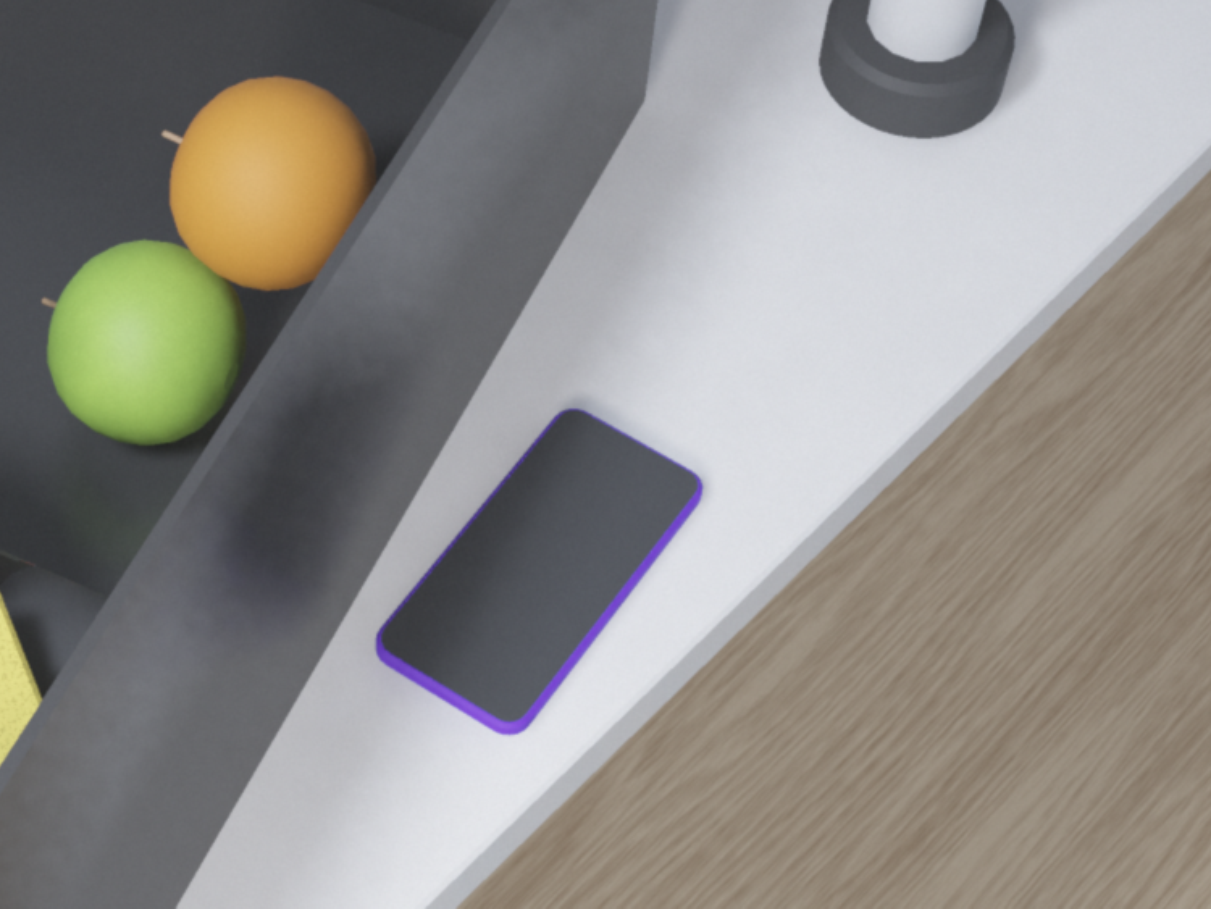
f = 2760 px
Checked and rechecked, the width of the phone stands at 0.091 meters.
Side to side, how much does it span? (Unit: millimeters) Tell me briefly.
91 millimeters wide.
